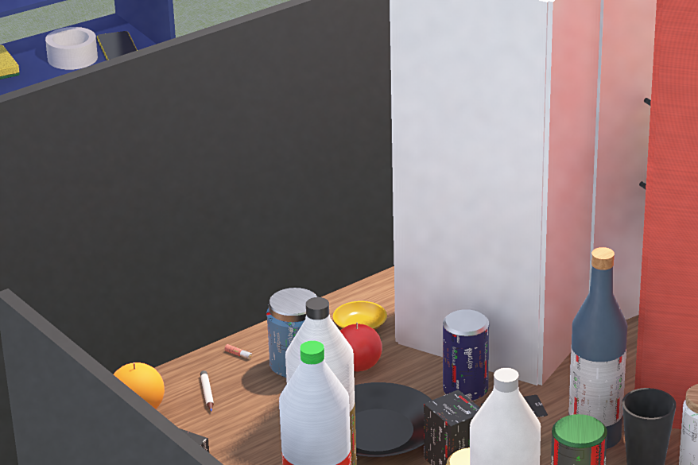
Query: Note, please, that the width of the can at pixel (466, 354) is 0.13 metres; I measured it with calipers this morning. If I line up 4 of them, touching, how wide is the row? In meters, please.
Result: Going by the figure you gave, it's 0.52 metres.
